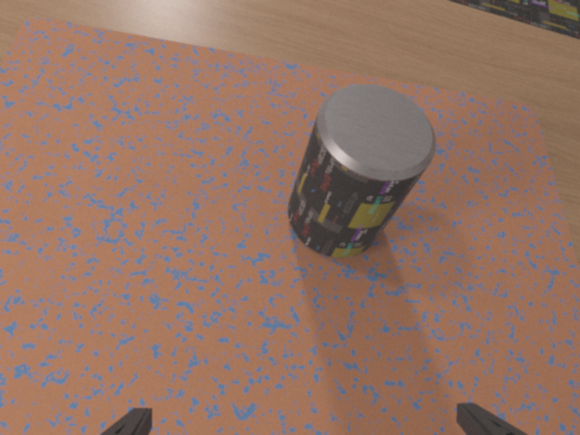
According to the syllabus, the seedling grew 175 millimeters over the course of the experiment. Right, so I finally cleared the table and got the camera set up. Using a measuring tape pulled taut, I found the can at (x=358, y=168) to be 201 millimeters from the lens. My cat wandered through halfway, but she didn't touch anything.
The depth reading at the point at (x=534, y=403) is 247 millimeters.
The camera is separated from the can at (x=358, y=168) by 201 millimeters.
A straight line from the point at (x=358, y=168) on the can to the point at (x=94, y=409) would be 152 millimeters long.
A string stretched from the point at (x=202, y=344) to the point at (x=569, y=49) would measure 380 millimeters.
